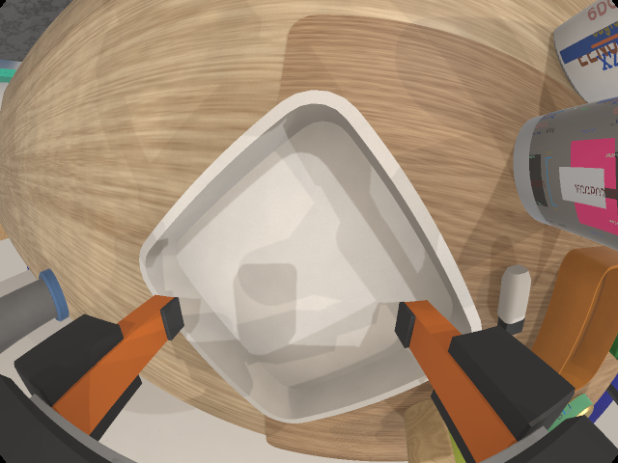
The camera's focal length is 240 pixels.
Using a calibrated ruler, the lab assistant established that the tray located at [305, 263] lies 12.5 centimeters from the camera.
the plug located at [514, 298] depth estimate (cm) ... 9.4
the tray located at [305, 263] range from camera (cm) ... 12.5
